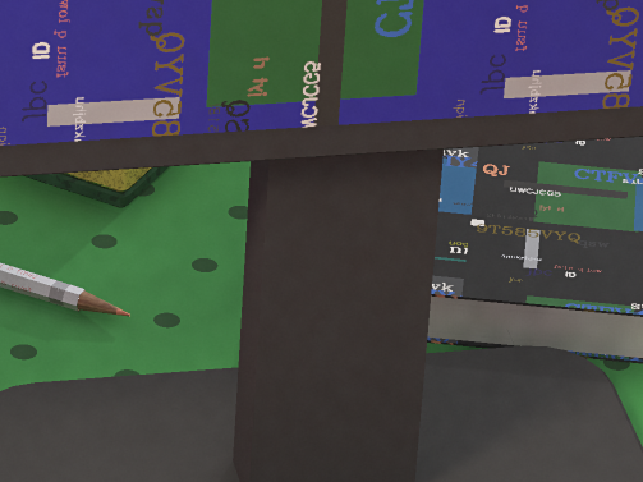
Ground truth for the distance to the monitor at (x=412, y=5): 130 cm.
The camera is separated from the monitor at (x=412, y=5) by 130 cm.
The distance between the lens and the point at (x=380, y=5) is 130 cm.
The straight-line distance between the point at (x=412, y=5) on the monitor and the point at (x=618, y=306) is 22 cm.
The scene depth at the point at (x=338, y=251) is 135 cm.
